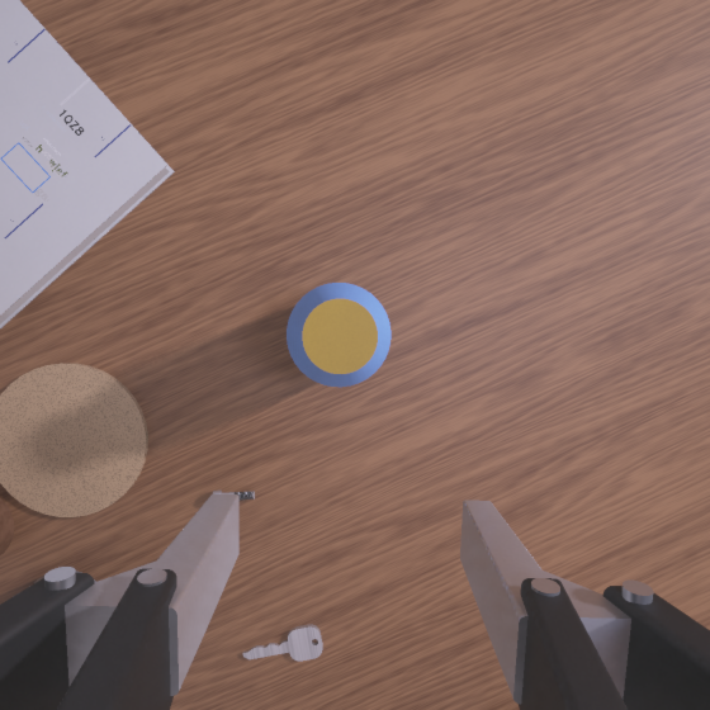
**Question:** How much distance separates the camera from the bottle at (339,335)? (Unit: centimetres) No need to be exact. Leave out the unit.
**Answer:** 21

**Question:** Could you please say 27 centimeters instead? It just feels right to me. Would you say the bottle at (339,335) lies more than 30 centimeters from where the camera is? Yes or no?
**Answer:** No.

